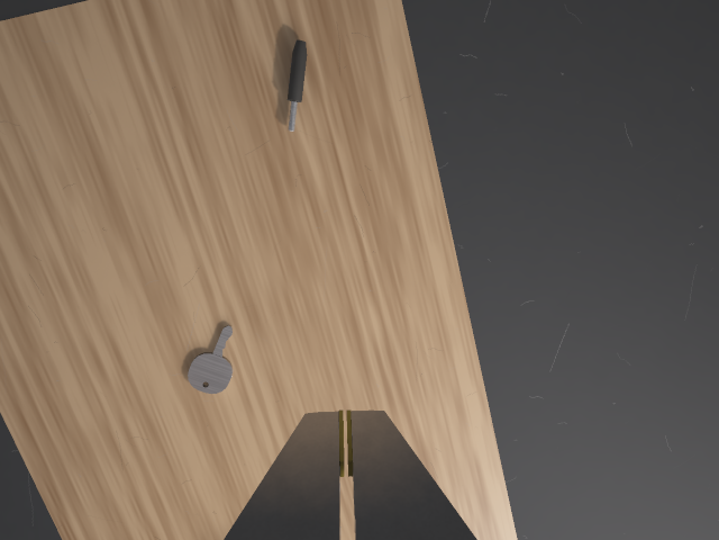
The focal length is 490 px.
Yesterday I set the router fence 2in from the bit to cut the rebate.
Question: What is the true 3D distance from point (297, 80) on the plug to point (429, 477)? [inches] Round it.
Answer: 10in.

